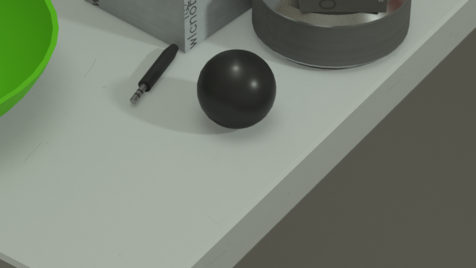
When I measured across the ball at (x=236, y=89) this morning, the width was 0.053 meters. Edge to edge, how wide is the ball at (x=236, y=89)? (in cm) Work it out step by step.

Physical size = 5.3 cm (as stated)
There's nothing to calculate: the width is 5.3 cm.
